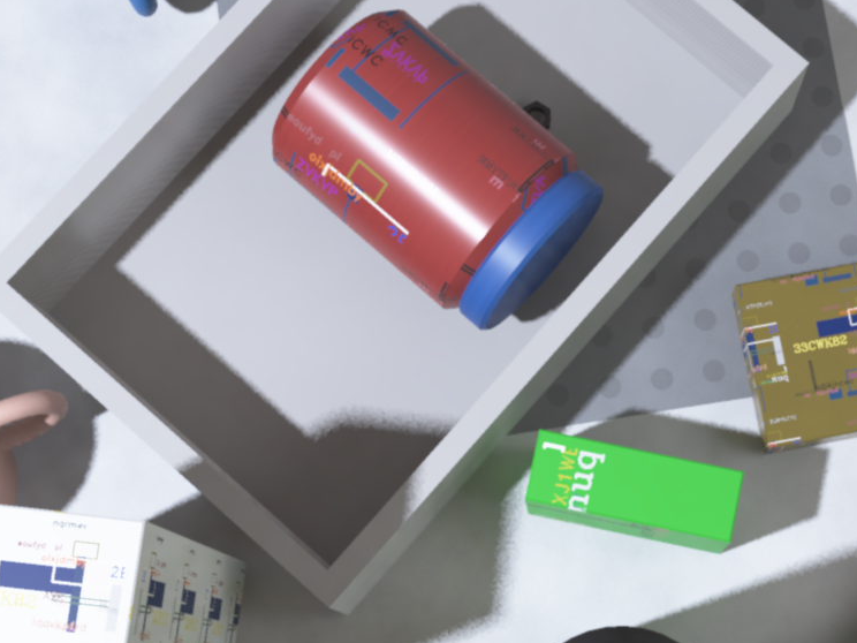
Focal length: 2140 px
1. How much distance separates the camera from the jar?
The jar sits about 87.8 cm away.
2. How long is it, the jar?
13.6 cm, roughly.
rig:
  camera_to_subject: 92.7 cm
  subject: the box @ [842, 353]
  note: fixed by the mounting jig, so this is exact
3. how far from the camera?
92.7 cm from the camera.
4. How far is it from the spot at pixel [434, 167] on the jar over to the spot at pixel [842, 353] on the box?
I get 19.6 cm.
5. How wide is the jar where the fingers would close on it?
8.5 cm wide.
